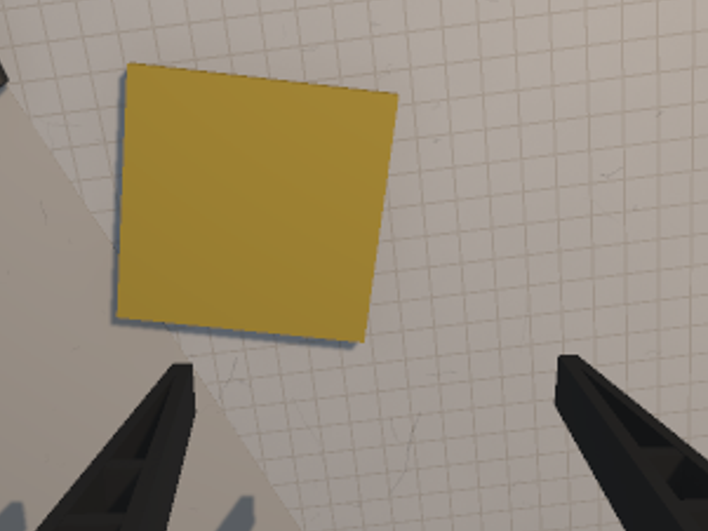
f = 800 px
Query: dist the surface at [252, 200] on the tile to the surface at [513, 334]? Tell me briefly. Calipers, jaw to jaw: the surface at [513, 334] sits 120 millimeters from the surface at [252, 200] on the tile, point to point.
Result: You said it's 120 millimeters.
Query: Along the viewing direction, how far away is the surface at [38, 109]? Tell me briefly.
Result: Depth: 294 millimeters.
